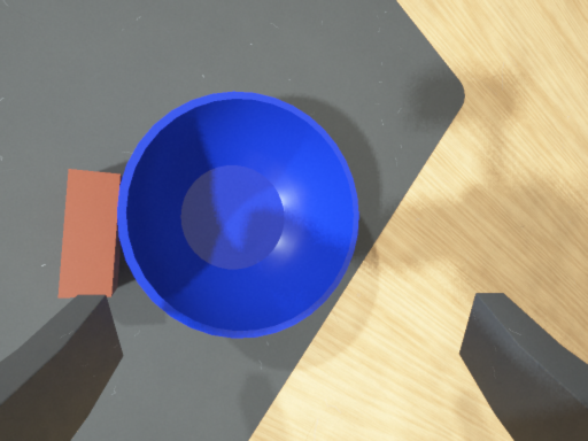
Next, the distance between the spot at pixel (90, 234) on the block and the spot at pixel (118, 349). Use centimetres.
Approximately 5.6 cm.
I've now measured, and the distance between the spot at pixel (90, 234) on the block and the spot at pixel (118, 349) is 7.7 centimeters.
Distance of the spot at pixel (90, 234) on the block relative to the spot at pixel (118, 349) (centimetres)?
7.7 cm.
